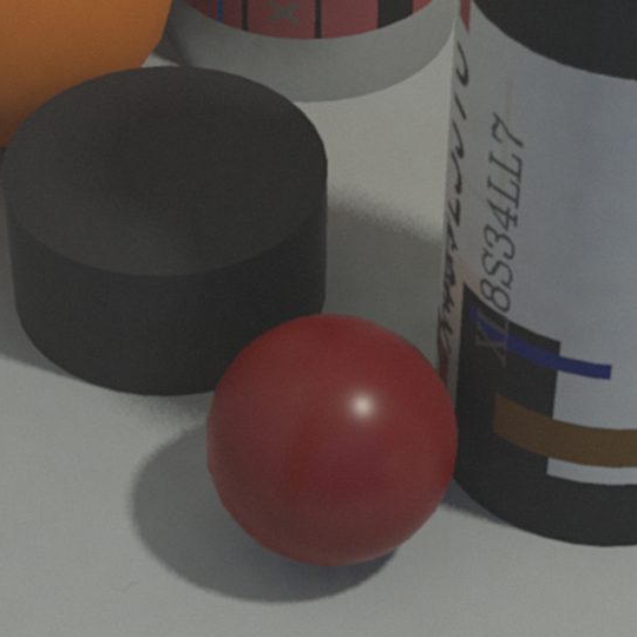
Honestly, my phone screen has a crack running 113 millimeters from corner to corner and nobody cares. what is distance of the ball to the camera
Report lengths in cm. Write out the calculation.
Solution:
True size ~ 3.9 cm
Edges: (207, 440), (457, 440)
Apparent size = 457 - 207 = 250 px
Focal length ~ 2550 px
Depth = focal length * true size / apparent size = 2550 * 3.9 / 250 = 39.8 cm
